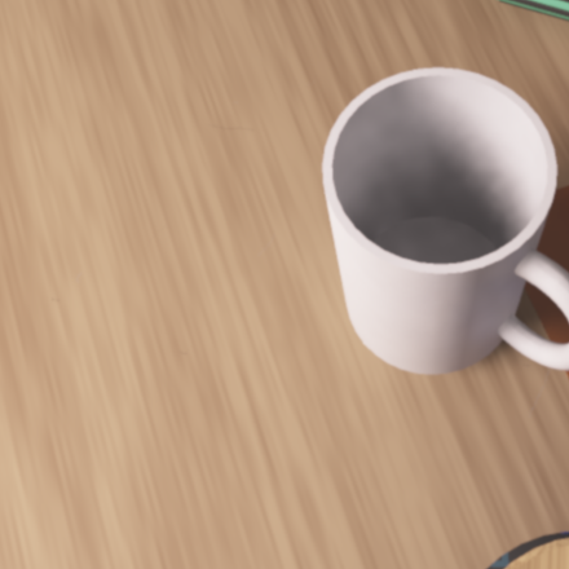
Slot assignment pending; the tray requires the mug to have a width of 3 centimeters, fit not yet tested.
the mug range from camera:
39 centimeters
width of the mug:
8 centimeters
